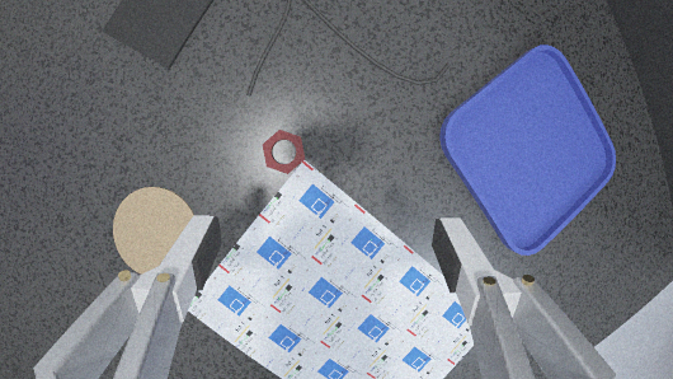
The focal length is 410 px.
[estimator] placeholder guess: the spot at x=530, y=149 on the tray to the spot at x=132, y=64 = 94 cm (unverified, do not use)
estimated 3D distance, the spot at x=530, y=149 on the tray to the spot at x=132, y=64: 45.5 cm
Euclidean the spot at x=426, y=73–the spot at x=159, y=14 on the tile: 29.3 cm
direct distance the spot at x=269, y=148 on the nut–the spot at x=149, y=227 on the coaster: 15.7 cm
